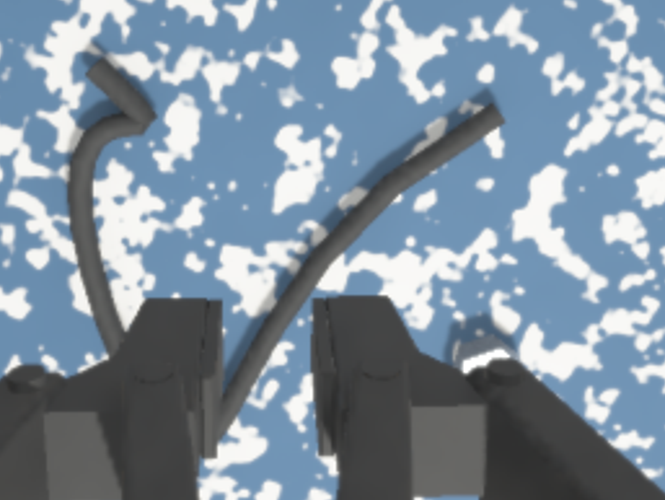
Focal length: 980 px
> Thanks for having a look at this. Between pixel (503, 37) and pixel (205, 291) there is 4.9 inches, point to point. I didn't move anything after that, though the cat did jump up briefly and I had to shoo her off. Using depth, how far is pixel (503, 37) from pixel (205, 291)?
4.9 inches
